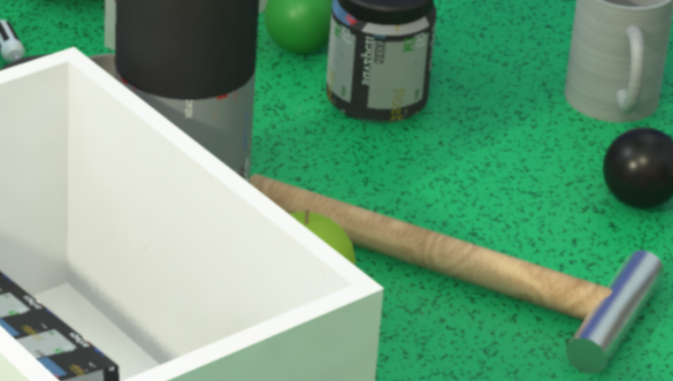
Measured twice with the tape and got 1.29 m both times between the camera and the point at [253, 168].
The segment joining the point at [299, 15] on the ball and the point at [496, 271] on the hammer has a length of 0.23 m.
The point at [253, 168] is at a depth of 1.29 m.
